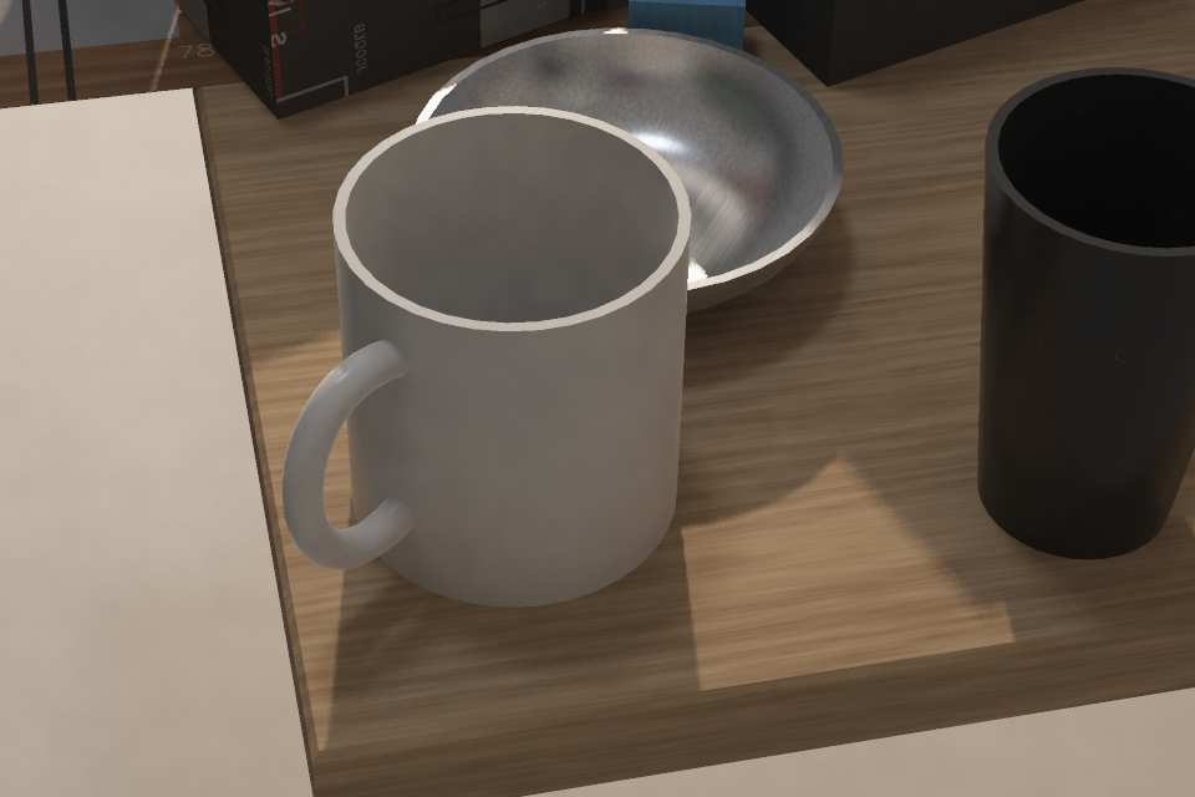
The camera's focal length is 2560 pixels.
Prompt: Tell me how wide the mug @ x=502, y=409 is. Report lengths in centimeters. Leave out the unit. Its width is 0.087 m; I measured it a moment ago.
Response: 8.7

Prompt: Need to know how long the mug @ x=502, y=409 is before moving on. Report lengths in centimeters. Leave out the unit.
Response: 12.7

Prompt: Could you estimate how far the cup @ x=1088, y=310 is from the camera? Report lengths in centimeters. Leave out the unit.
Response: 60.6

